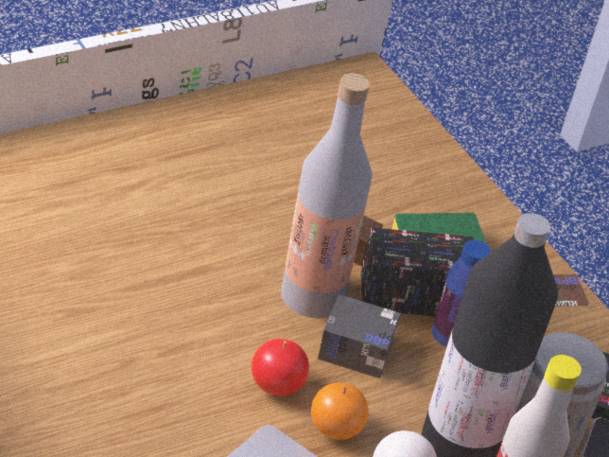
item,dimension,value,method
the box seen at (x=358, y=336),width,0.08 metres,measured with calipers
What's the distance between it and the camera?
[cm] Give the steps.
True size ≈ 8.0 cm (given)
Opposite edges: (326, 325), (391, 346)
Apparent size = √((391 - 326)² + (346 - 325)²) = 68 px
Focal length ≈ 1450 px
Distance from the camera = focal length · true size / apparent size = 1450 · 8.0 / 68 = 170.6 cm
